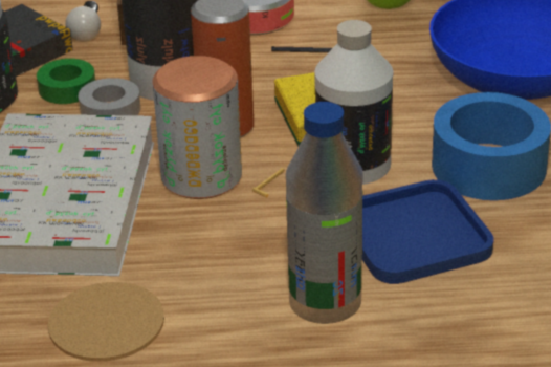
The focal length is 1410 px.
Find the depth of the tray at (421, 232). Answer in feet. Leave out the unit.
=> 4
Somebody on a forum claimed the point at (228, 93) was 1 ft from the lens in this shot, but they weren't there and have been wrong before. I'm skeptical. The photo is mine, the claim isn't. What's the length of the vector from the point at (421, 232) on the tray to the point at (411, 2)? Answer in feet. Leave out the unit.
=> 1.4
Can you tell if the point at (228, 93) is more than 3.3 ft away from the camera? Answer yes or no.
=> Yes
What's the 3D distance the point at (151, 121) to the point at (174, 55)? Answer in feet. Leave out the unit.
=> 0.2
